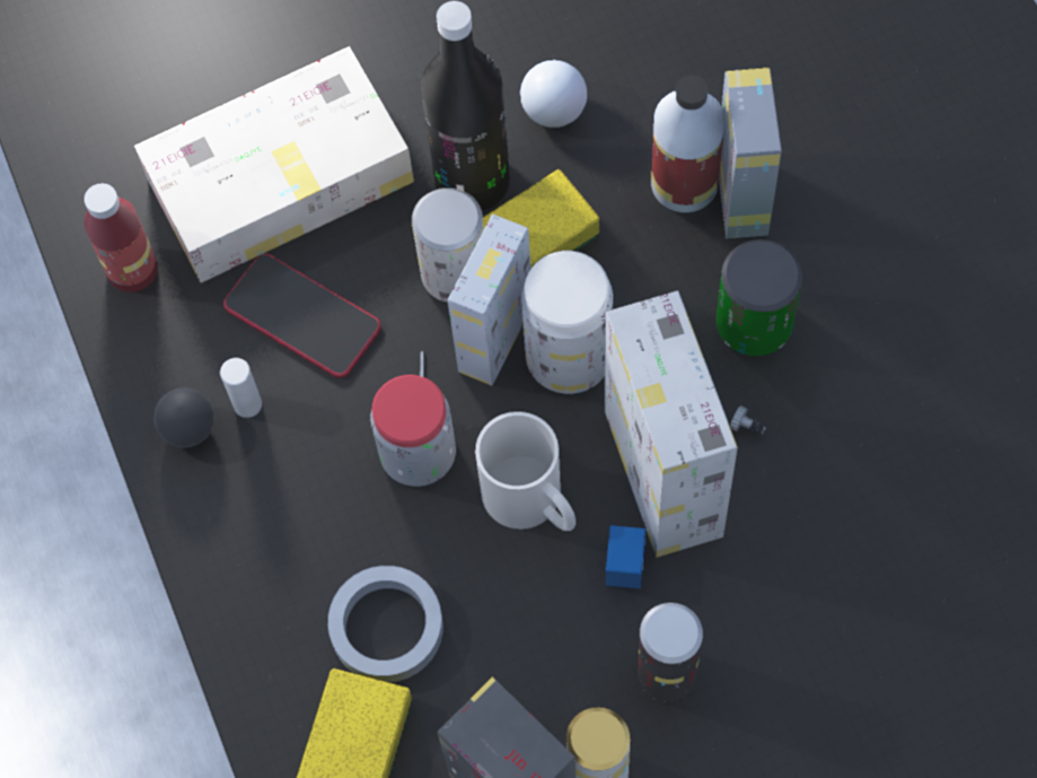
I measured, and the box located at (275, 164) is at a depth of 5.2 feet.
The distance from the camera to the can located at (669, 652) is 4.5 feet.
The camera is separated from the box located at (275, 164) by 5.2 feet.
